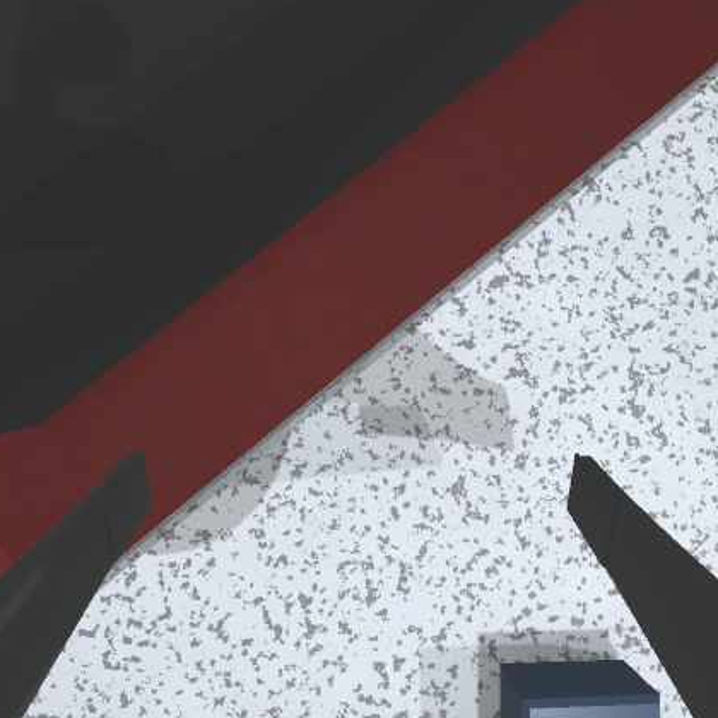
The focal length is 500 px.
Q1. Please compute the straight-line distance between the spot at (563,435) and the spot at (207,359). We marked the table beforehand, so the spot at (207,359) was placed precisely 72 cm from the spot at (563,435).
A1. 72 cm.

